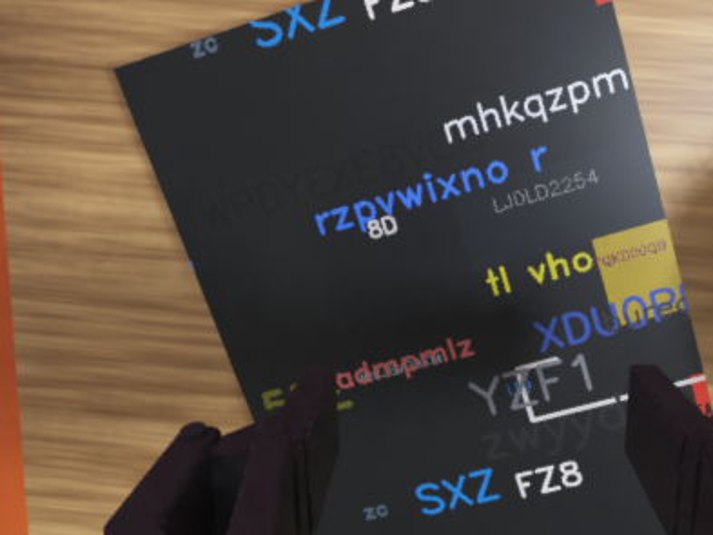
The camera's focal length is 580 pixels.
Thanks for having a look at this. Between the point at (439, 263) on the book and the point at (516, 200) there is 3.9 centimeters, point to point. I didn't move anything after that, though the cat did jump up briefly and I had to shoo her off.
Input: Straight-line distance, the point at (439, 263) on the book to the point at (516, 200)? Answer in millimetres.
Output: 39 millimetres
